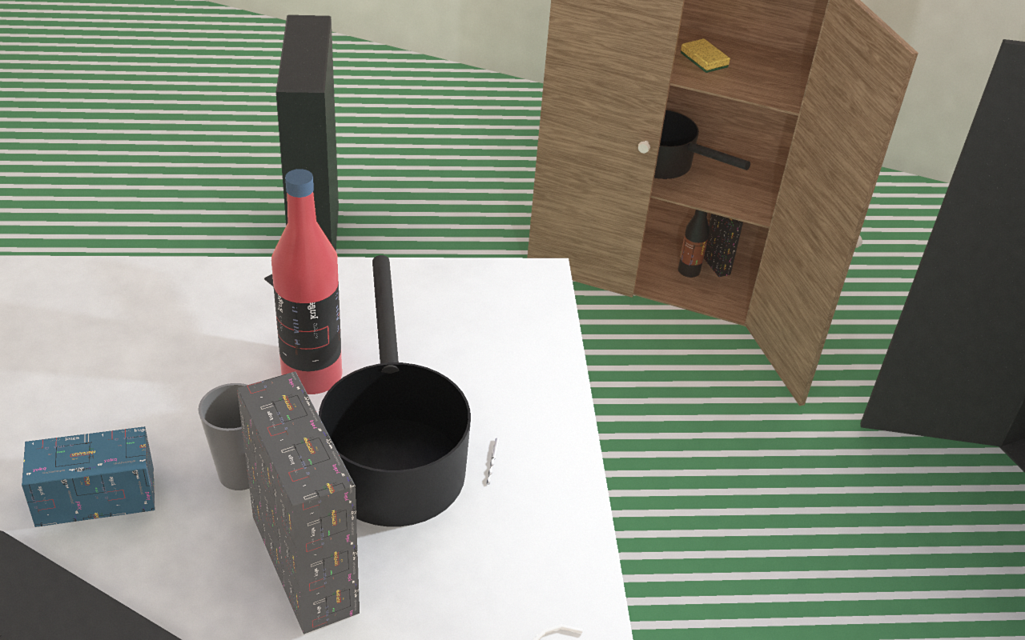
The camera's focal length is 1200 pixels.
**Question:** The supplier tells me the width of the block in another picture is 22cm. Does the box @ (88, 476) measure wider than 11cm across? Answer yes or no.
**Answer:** No

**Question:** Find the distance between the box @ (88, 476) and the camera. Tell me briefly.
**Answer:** Estimated at 128cm.

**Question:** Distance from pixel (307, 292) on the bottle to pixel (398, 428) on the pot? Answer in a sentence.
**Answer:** They're about 20cm apart.

